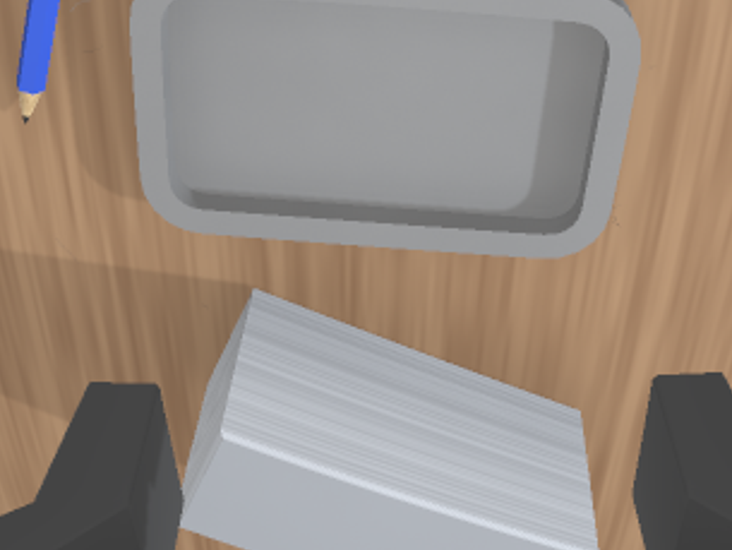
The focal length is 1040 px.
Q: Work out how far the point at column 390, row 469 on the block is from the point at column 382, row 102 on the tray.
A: 8.8 cm
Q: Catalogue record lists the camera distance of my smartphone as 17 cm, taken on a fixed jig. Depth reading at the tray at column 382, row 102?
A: 24 cm
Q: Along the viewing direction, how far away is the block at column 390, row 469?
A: 25 cm
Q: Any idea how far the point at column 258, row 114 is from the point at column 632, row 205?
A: 9.6 cm
